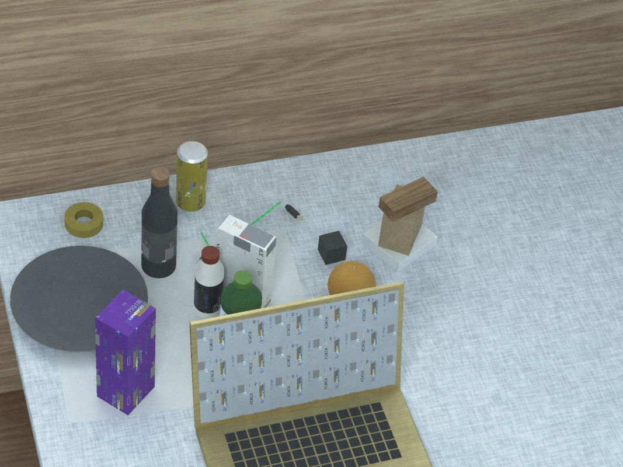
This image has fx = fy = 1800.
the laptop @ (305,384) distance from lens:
2.9 m
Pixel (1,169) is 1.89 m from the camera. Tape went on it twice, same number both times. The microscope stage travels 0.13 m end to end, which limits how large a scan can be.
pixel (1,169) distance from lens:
1.89 m
